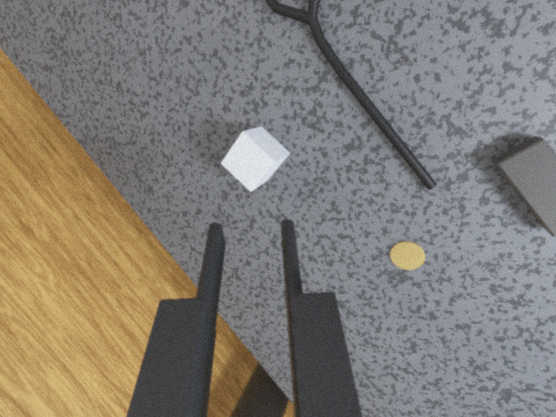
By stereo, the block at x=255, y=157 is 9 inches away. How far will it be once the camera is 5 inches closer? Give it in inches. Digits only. 4
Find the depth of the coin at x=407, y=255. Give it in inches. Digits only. 10
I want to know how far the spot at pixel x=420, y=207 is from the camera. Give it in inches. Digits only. 9
